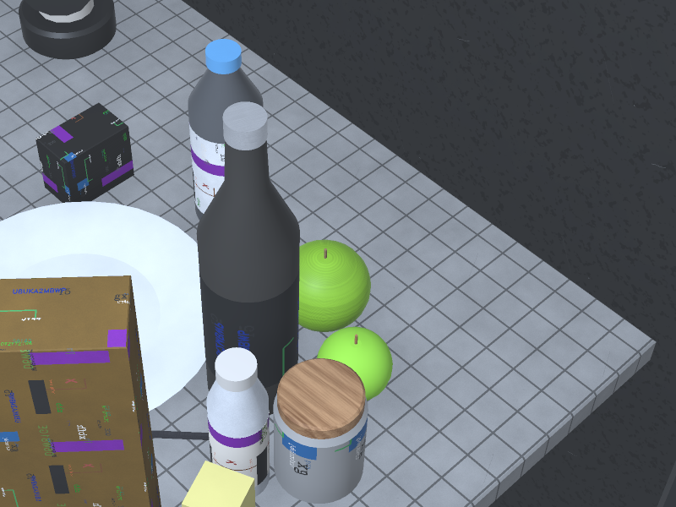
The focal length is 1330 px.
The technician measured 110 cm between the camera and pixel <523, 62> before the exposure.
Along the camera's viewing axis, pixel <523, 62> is 110 cm out.
